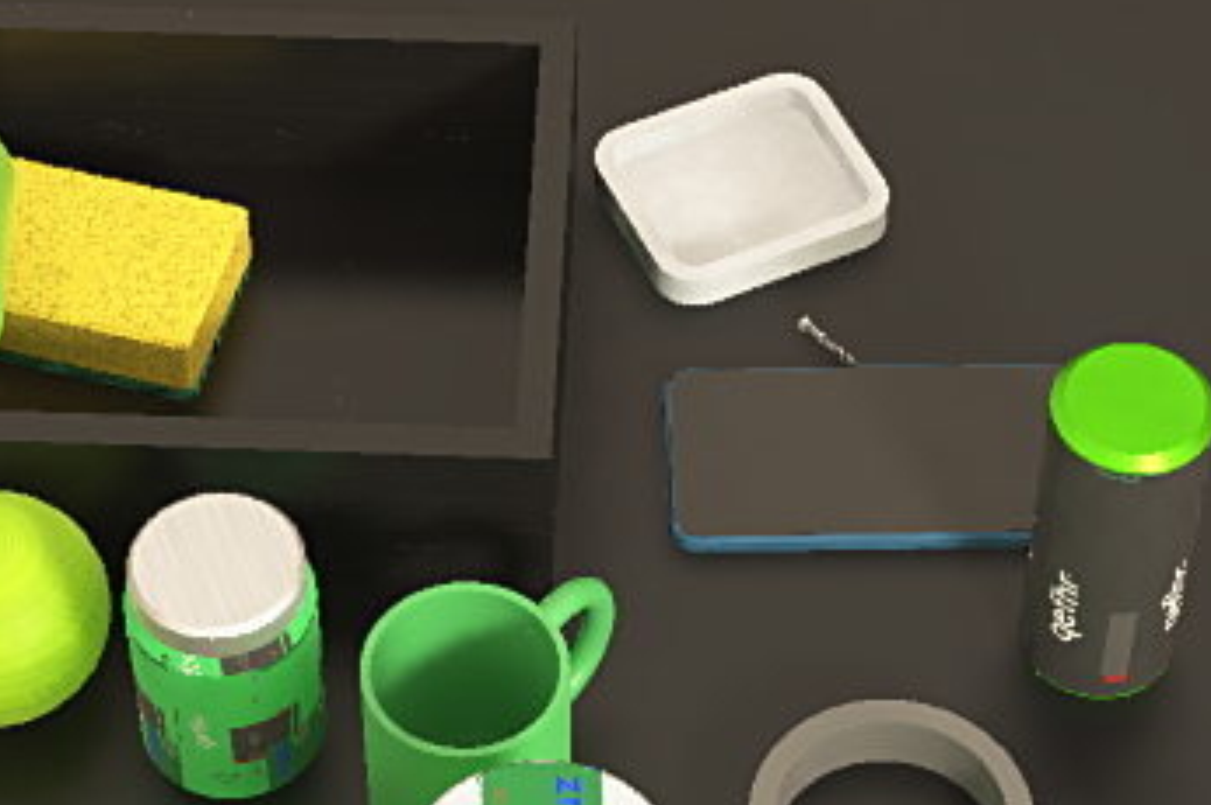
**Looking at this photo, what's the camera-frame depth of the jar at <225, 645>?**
roughly 1.3 m

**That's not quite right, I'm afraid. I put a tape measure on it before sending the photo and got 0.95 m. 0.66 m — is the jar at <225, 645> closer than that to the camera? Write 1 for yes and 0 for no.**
0

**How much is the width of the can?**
roughly 0.04 m

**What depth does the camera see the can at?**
roughly 0.96 m

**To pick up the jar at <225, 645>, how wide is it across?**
roughly 0.04 m

